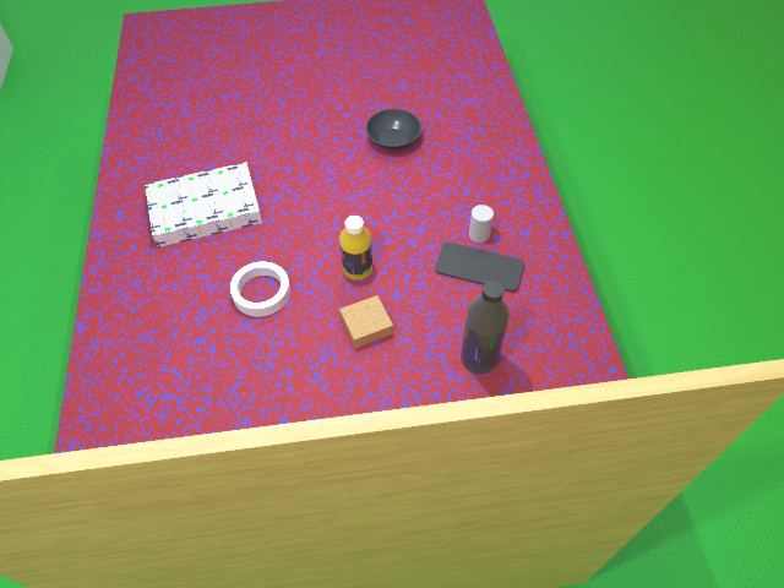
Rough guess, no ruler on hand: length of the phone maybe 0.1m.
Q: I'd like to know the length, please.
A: 0.15m
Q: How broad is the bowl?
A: 0.11m
